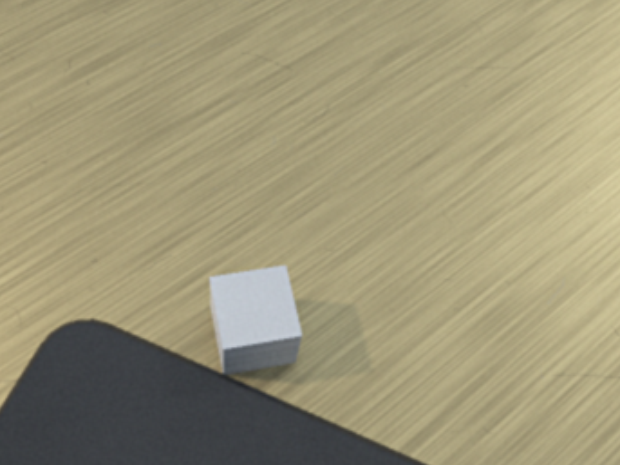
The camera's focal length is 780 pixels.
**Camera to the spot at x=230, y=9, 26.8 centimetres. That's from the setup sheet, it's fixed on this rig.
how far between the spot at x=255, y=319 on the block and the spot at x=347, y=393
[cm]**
3.5

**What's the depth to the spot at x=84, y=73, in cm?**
24.9

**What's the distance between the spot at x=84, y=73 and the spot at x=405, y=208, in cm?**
11

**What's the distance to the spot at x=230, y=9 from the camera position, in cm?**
26.8

